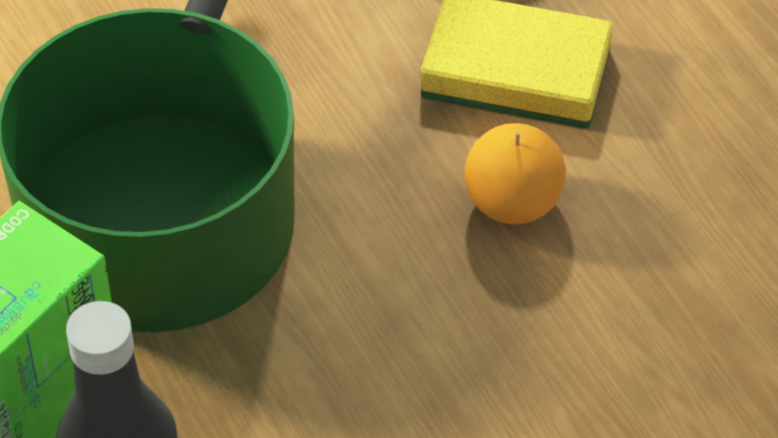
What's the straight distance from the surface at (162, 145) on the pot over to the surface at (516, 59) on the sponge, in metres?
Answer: 0.22 m
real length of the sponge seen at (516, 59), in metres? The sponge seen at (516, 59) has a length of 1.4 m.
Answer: It looks closer to 0.11 m, so I'd double-check that 1.4 m.
